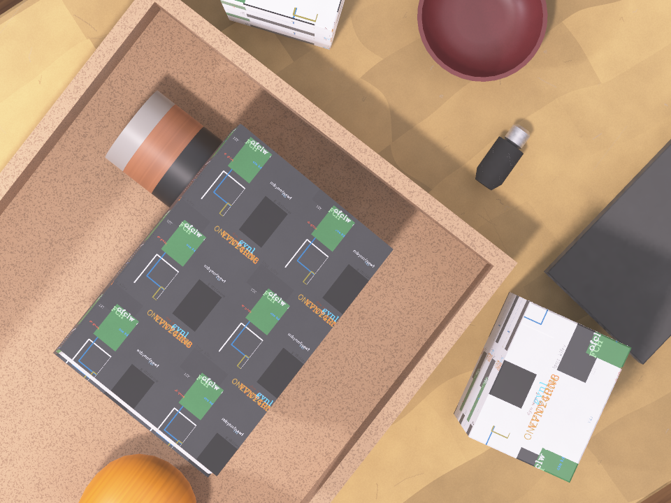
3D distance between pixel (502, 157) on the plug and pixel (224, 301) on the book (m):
0.22
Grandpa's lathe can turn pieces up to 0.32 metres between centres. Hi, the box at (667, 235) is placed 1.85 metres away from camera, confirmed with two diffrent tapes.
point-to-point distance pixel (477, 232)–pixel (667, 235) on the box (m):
0.14
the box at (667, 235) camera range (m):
1.85
